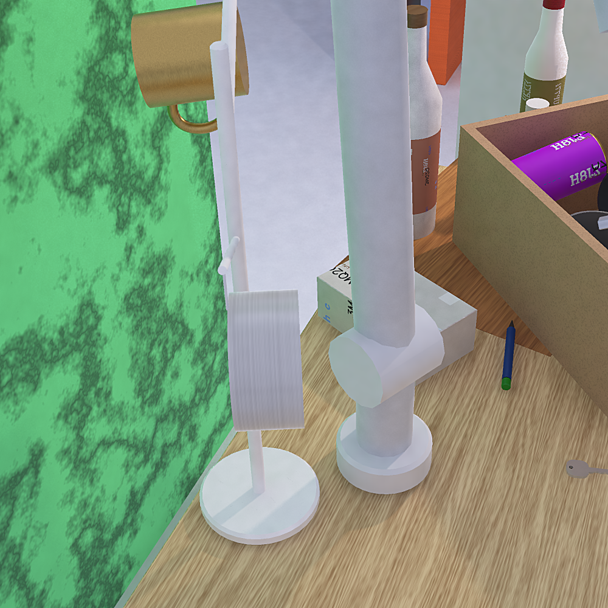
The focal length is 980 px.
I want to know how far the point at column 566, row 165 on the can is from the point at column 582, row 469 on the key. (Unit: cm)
38.1 cm
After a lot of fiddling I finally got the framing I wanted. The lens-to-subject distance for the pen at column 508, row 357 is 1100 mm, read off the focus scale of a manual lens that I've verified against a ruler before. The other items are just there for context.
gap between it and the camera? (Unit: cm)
110 cm
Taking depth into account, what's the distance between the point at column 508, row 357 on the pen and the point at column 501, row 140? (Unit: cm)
28.8 cm
